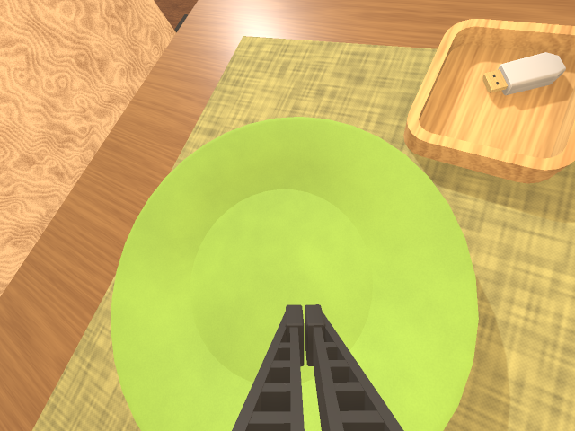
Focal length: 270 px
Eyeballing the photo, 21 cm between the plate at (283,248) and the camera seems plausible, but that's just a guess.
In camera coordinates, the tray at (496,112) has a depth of 17.1 cm.
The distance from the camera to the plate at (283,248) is 18 cm.
